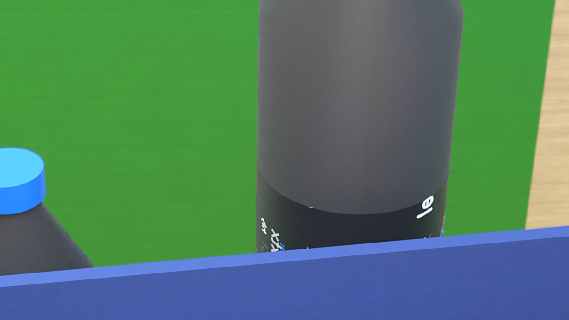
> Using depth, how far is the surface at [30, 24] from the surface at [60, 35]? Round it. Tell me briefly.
It comes to 4 centimeters.
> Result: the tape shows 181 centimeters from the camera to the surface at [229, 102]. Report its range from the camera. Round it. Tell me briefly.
That's 181 centimeters.
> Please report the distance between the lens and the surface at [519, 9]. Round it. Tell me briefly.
That's 177 centimeters.
